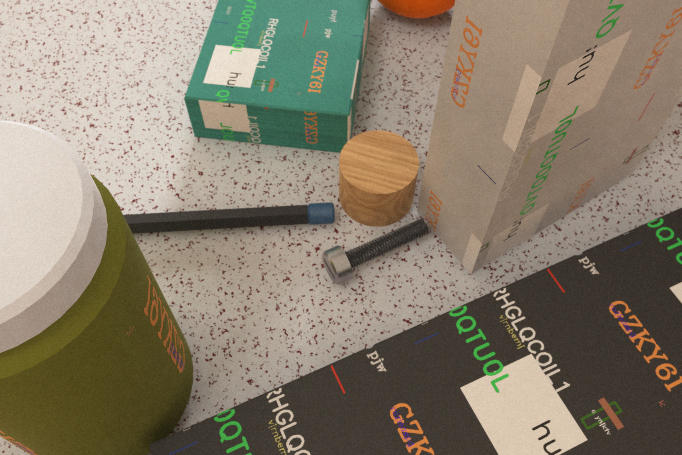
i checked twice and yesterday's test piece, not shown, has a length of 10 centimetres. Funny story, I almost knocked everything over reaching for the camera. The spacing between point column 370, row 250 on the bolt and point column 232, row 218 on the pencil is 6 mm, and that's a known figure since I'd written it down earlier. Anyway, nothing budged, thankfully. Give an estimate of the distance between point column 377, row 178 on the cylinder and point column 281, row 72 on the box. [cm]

roughly 7 centimetres

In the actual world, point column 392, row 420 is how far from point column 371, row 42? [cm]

roughly 21 centimetres

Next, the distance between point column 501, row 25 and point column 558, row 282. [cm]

roughly 11 centimetres

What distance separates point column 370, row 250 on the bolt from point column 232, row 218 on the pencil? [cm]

It looks closer to 6 centimetres, so I'd double-check that 6 mm.

